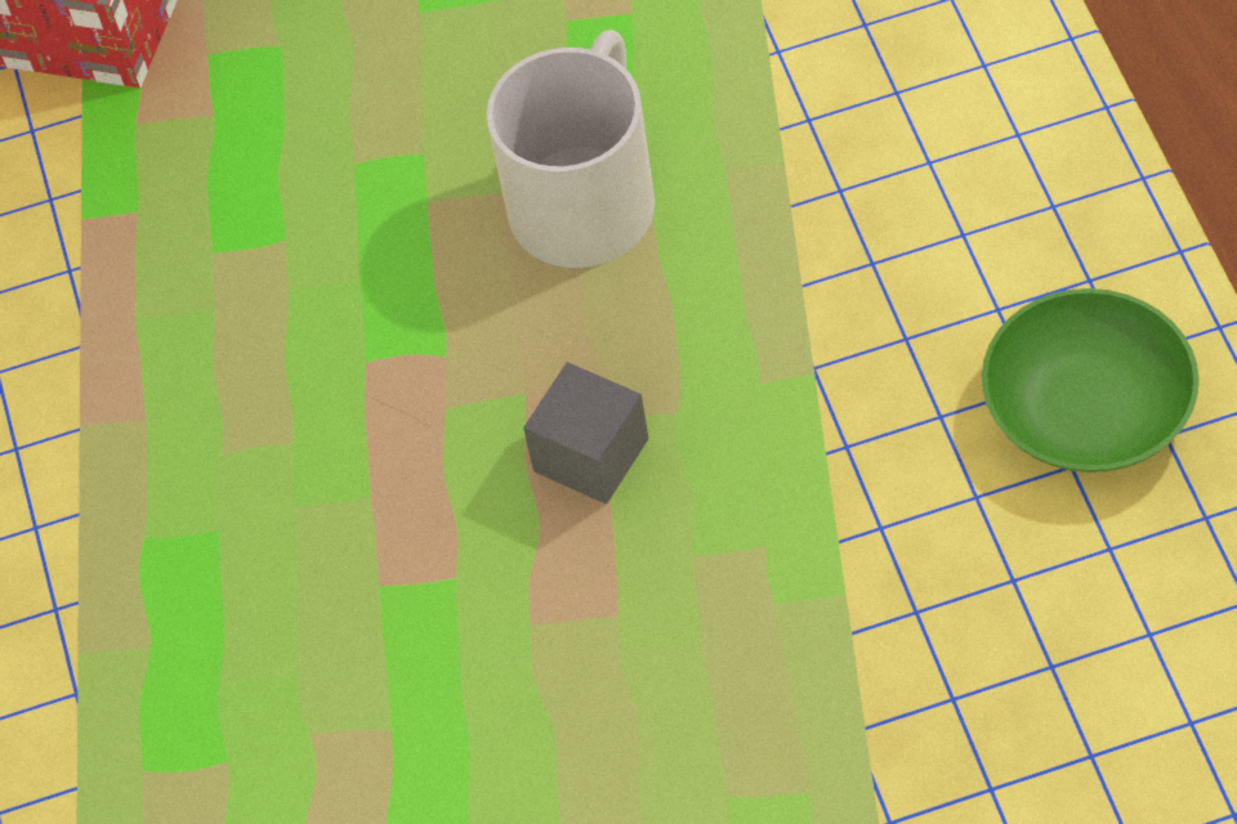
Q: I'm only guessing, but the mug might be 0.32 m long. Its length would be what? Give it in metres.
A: 0.12 m
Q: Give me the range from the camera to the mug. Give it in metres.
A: 1.74 m
